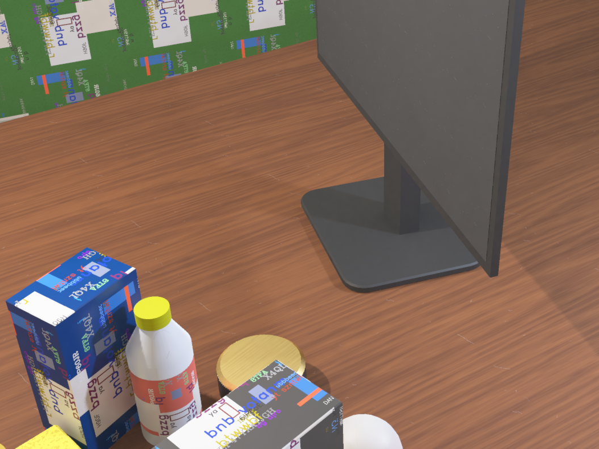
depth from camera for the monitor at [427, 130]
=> about 848 mm
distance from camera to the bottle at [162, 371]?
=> about 731 mm
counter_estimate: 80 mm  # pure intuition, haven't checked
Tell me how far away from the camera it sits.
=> about 731 mm
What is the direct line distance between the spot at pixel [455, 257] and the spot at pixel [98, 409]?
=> about 440 mm
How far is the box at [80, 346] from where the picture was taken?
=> about 714 mm
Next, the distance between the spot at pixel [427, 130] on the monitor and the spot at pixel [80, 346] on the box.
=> about 387 mm
